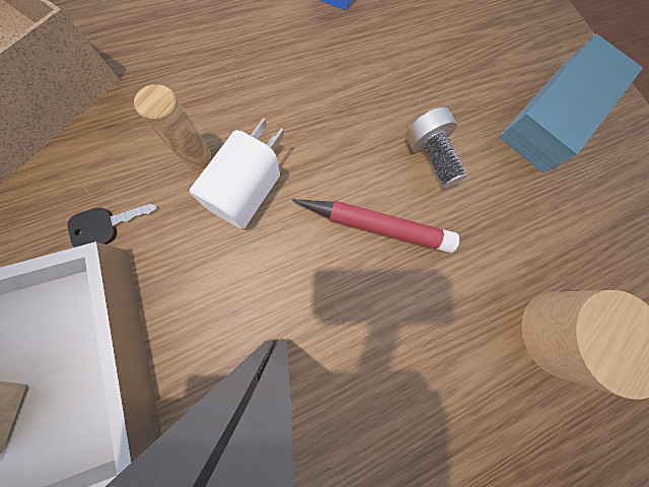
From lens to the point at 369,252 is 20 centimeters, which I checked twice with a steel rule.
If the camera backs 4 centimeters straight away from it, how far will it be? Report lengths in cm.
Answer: 24
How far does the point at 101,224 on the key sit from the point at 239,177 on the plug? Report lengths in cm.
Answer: 11.4
